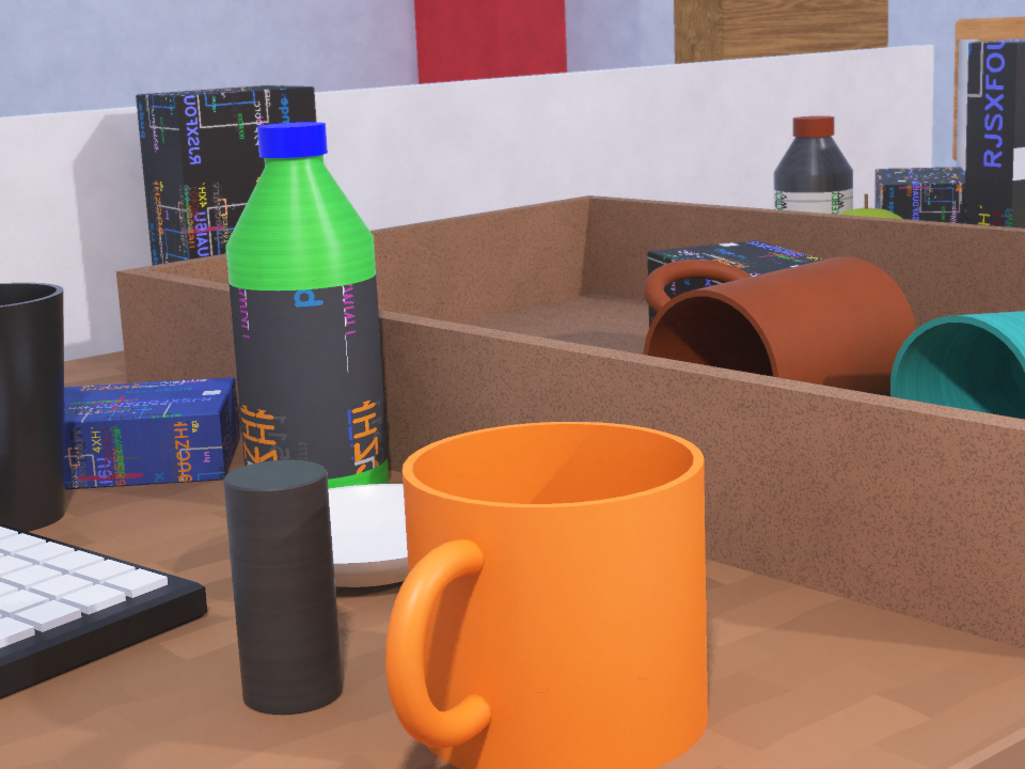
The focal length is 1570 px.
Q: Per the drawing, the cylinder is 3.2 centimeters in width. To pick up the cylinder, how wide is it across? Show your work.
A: Real size ≈ 3.2 cm (as stated)
No estimate is needed, so the answer is 3.2 cm.
